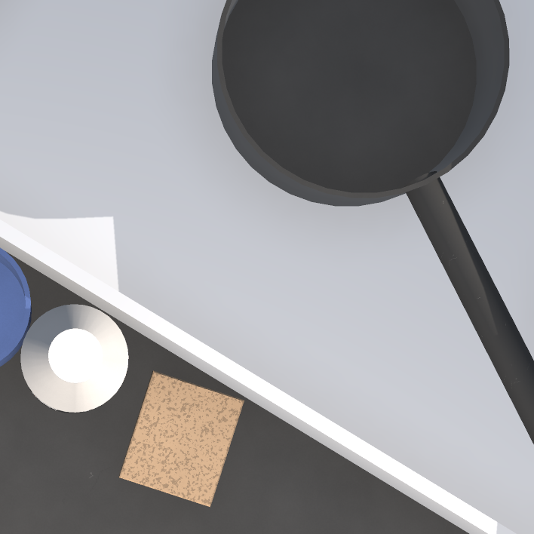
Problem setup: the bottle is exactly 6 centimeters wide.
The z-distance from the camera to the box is 172 centimeters.
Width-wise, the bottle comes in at 6 centimeters.
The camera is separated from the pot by 175 centimeters.
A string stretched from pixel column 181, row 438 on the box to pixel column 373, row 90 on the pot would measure 24 centimeters.
